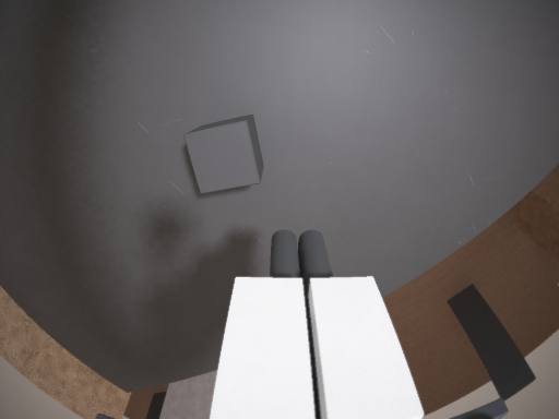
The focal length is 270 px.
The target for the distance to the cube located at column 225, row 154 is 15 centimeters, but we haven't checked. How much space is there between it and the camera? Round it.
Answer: 21 centimeters
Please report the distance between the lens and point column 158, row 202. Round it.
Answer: 29 centimeters
